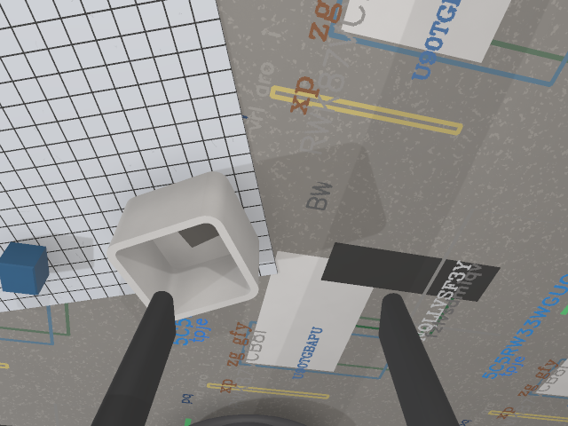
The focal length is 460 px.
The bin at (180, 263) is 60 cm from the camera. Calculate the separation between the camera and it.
Based on your figure, 60 cm.
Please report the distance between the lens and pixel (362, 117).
Depth: 49.3 cm.
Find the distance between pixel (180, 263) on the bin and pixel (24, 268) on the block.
Straight line: 18.2 cm.
